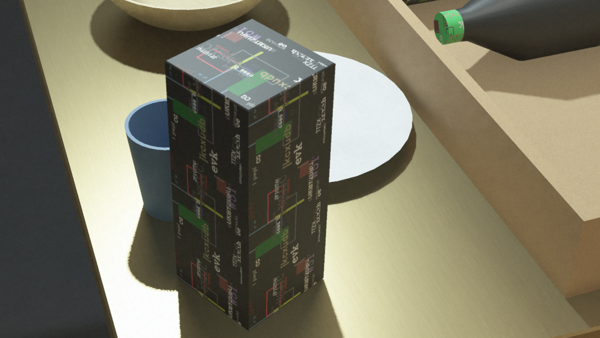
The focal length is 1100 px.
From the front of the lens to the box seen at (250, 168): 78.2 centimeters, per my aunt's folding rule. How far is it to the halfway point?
39.1 centimeters
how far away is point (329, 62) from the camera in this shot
around 80.1 centimeters
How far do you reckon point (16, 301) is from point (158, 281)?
around 144.8 centimeters
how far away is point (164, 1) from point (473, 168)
around 45.5 centimeters
